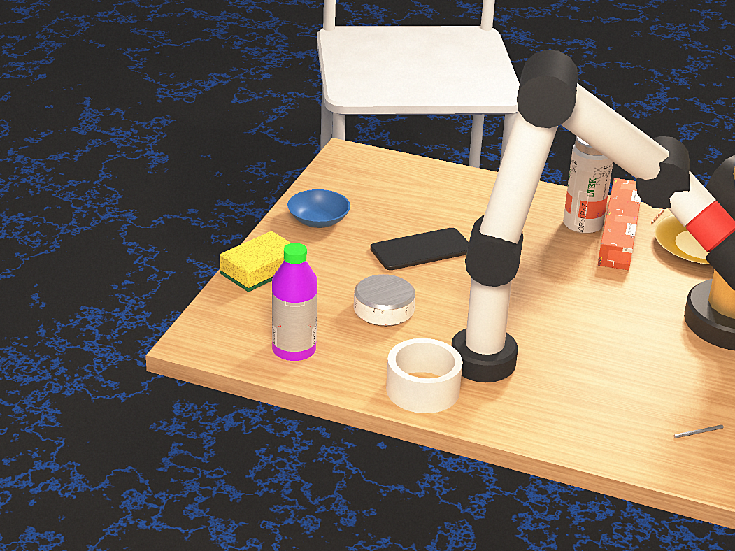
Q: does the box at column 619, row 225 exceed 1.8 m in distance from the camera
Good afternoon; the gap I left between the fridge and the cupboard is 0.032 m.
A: Yep.
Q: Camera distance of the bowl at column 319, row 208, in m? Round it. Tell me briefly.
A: 2.2 m.
